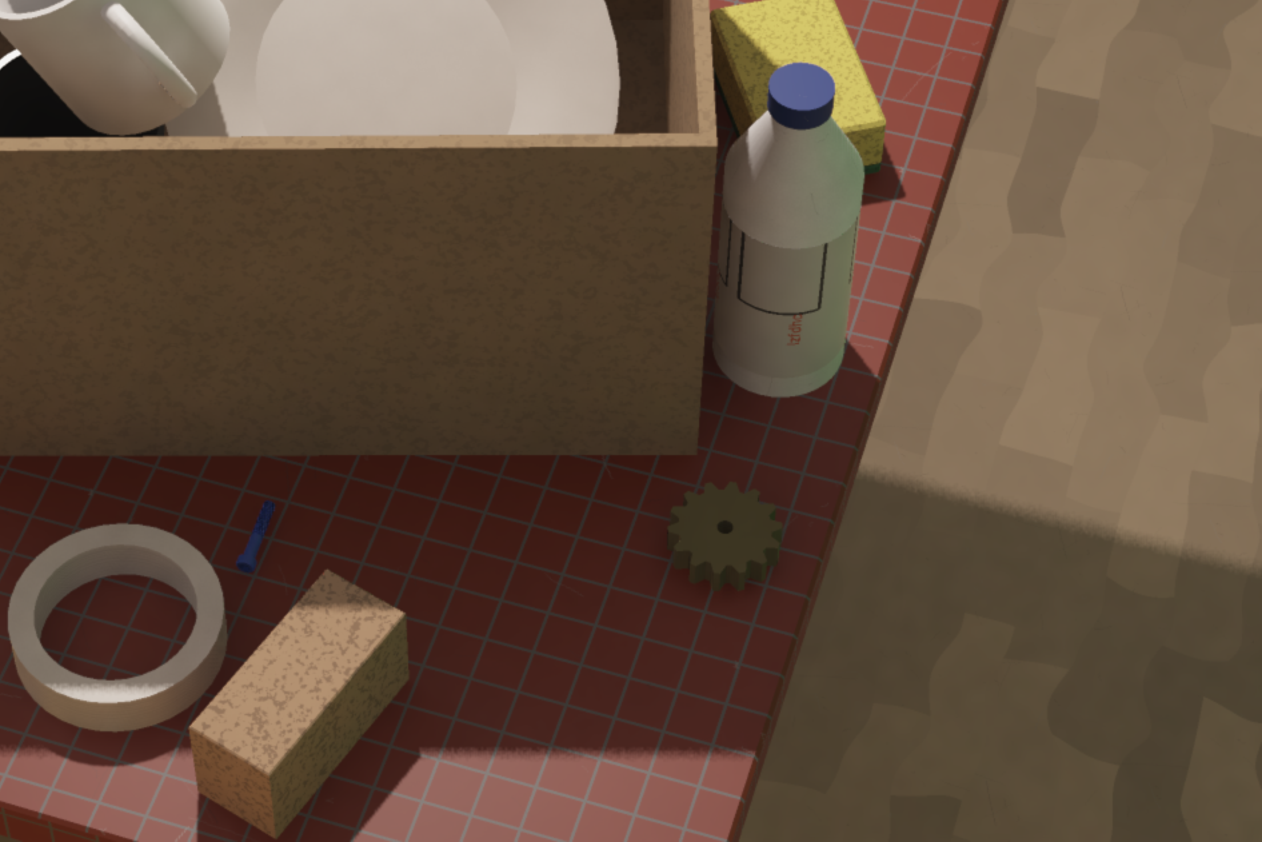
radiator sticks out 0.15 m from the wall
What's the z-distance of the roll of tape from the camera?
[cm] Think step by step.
Real span ≈ 9.9 cm
Opposite edges: (11, 642), (224, 612)
Span in pixels = √((224 − 11)² + (642 − 612)²) = 215 px
Focal length ≈ 3310 px
Depth = focal length × real span ÷ span in pixels = 3310 × 9.9 ÷ 215 = 152.4 cm
